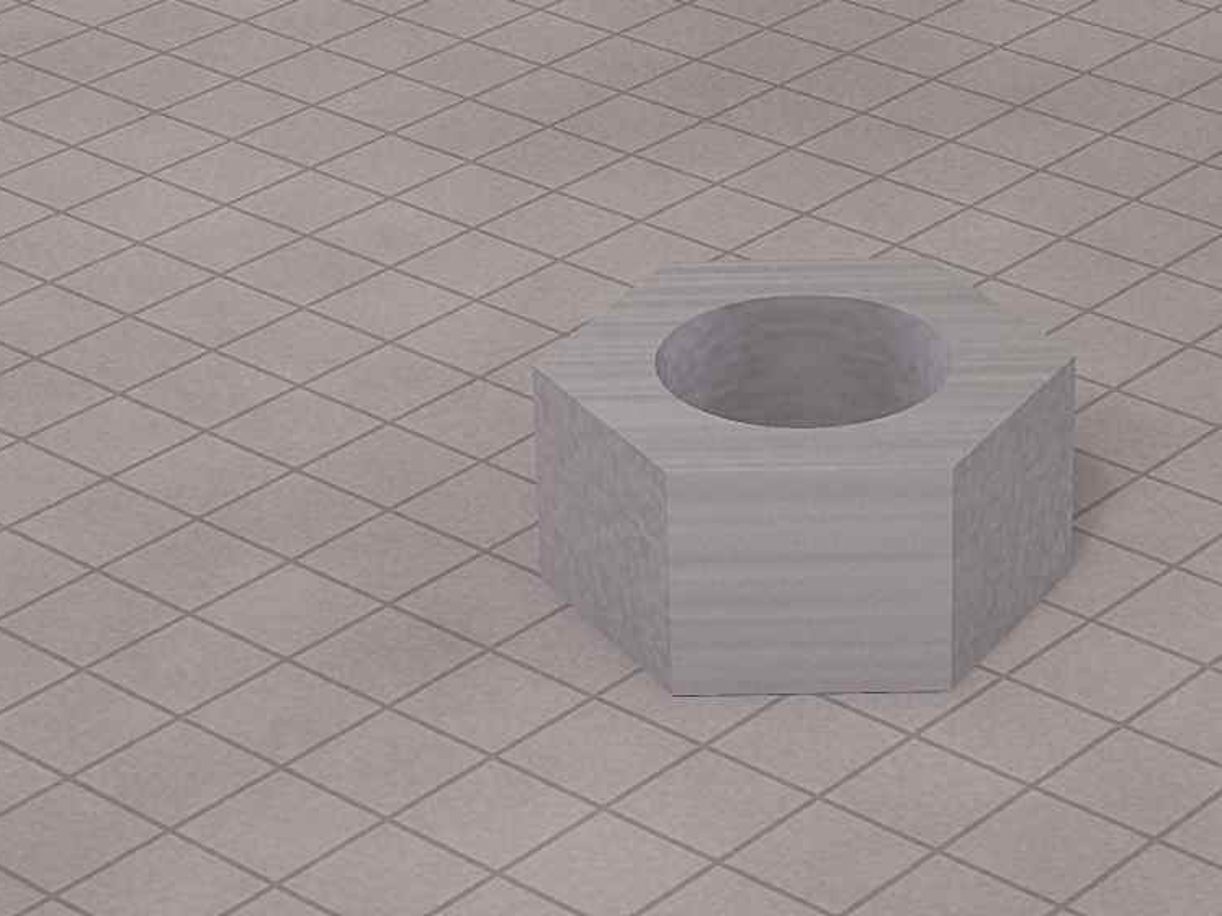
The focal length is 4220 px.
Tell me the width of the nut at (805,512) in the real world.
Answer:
~4.4 centimeters.
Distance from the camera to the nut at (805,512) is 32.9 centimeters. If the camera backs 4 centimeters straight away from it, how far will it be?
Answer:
36.9 centimeters.
